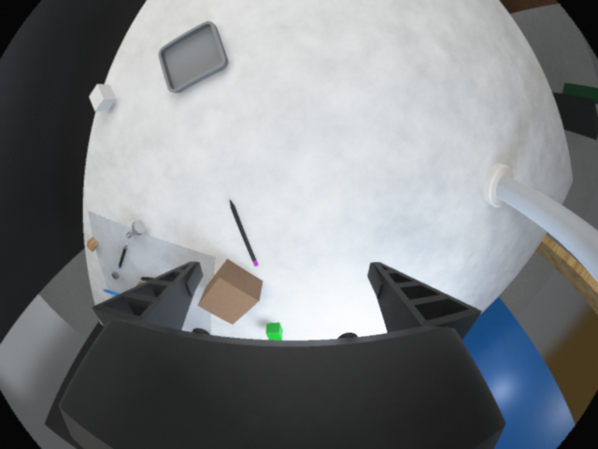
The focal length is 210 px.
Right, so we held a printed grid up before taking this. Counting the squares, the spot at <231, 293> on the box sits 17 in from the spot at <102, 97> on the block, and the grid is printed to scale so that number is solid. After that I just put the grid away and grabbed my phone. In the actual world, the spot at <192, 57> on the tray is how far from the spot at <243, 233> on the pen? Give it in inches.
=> approximately 12.1 in
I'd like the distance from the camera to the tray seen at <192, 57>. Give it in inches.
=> approximately 8.8 in
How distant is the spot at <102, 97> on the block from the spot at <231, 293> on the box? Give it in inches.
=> 17 in
